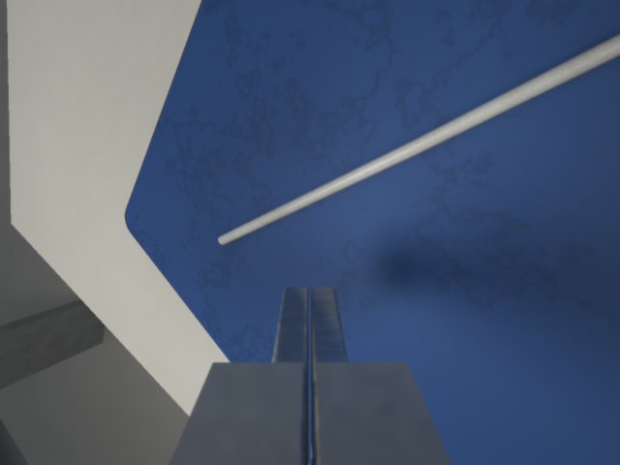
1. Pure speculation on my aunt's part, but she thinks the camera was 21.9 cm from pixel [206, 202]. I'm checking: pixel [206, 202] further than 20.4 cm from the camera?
no
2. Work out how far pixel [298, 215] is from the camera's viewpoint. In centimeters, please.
around 14.6 cm
